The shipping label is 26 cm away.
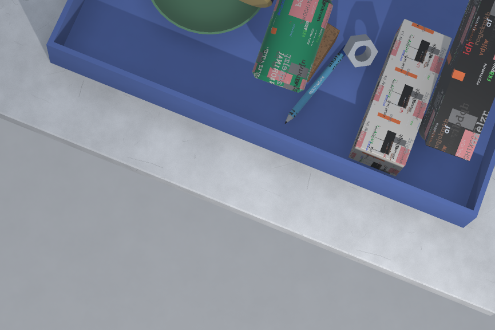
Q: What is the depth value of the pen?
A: Depth: 177 cm.
